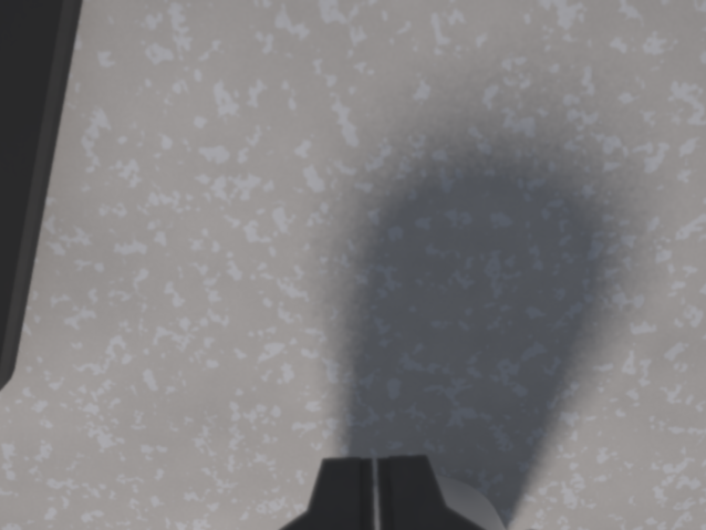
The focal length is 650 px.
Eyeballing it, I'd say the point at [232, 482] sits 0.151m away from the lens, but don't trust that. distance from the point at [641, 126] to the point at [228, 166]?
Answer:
0.108m
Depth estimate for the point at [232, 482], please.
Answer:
0.213m
